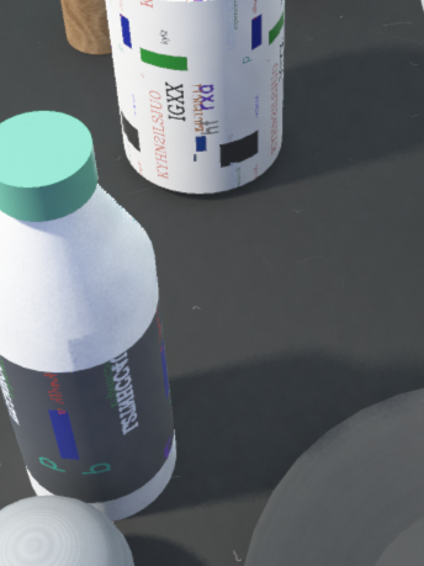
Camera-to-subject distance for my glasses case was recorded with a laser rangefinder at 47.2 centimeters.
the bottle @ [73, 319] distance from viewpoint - 29.8 centimeters
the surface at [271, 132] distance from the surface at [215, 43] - 6.9 centimeters
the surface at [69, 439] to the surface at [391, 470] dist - 11.8 centimeters
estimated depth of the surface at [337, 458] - 37.5 centimeters
